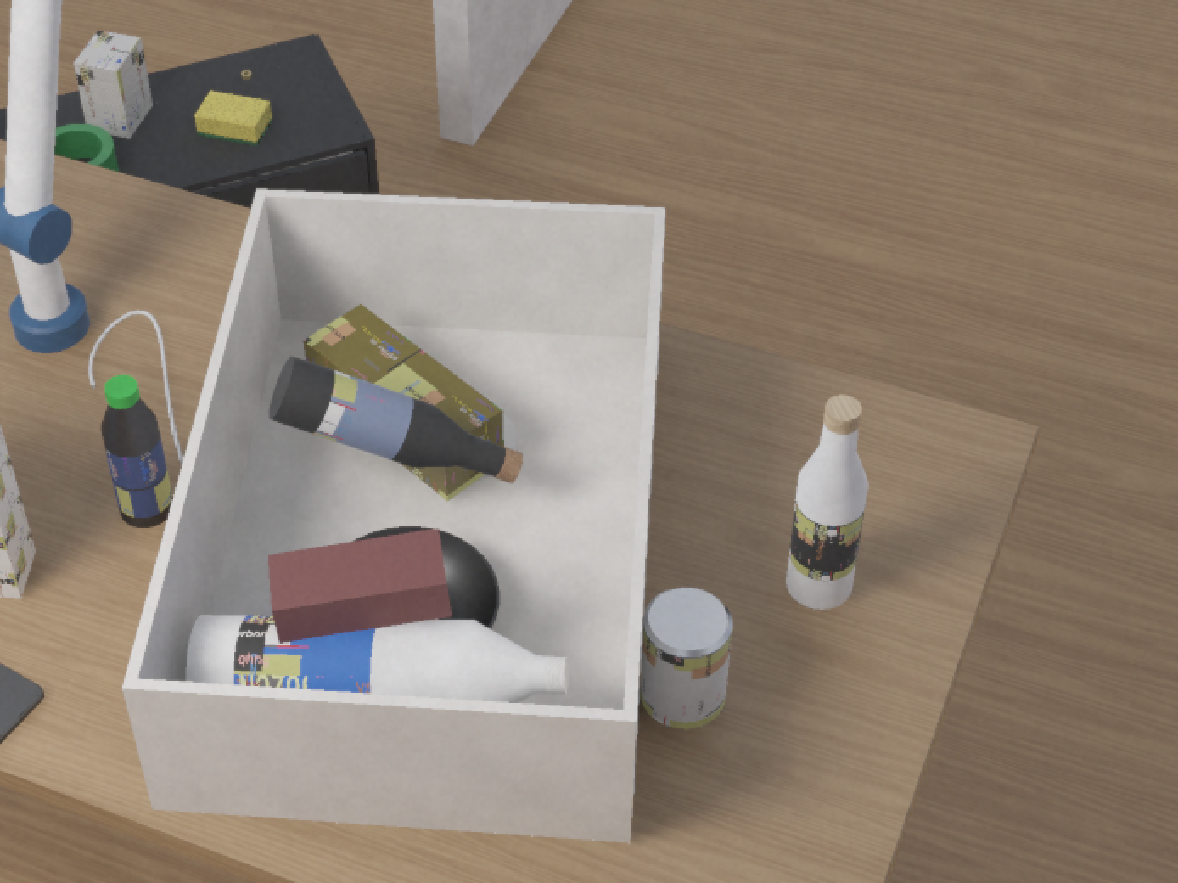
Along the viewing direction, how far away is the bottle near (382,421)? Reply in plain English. It's roughly 6.1ft from the lens.
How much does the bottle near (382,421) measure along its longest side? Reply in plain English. Probably 0.8ft.
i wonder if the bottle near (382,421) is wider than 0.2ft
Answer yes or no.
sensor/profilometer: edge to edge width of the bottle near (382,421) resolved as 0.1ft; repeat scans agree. no
